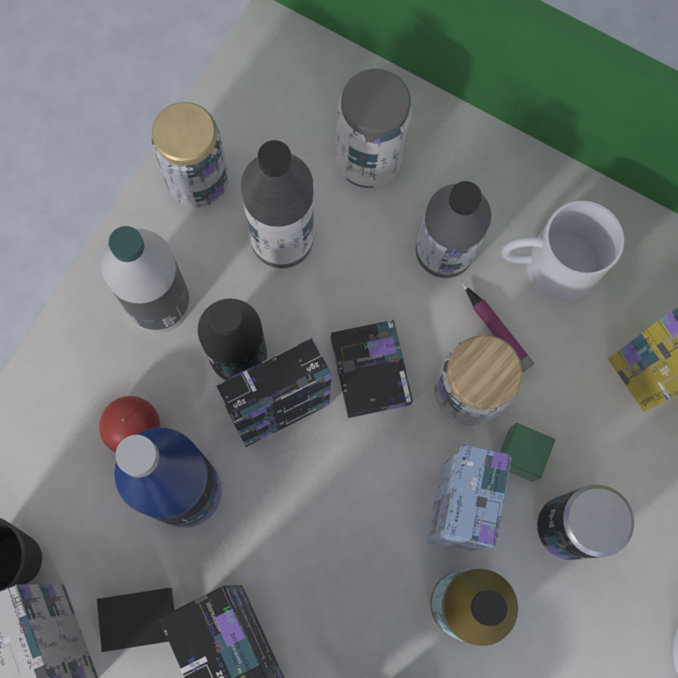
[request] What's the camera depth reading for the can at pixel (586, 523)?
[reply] About 92.7 cm.
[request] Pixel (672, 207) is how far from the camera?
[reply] About 112.5 cm.
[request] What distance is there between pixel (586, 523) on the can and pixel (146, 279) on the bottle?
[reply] About 46.5 cm.
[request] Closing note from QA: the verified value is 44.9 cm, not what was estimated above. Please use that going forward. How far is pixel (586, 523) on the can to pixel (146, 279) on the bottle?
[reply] 44.9 cm.
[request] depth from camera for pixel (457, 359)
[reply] About 94.9 cm.
